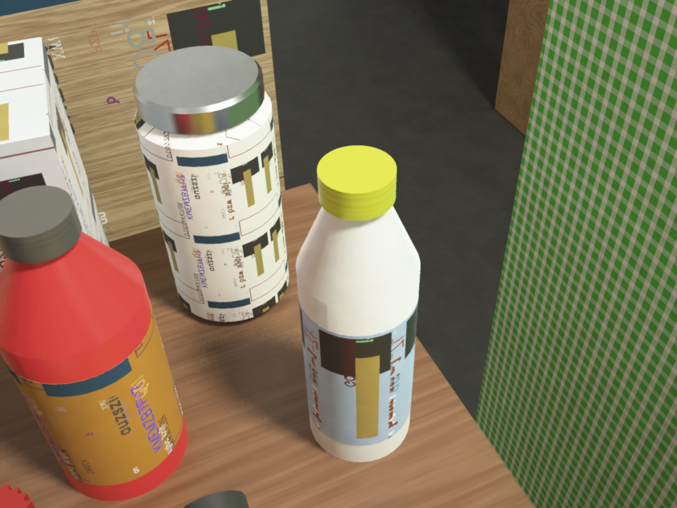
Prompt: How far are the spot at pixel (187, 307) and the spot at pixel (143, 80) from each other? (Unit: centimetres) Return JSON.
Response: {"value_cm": 14.3}

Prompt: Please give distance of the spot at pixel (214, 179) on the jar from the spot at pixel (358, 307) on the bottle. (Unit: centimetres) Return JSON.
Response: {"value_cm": 11.4}

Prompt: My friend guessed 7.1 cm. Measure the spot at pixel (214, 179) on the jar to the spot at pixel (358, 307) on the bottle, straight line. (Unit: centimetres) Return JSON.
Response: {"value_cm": 11.4}

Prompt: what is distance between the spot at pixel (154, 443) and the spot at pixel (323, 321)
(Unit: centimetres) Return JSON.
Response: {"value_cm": 10.8}

